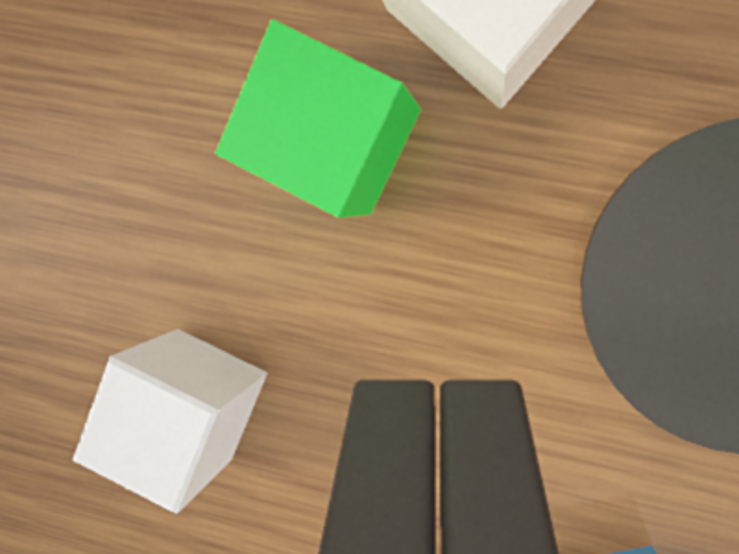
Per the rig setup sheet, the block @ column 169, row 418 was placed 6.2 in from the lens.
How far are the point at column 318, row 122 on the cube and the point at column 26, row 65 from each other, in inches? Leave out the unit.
4.9
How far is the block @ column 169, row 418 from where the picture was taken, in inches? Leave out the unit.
6.2
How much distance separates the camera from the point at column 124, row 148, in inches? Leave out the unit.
7.4
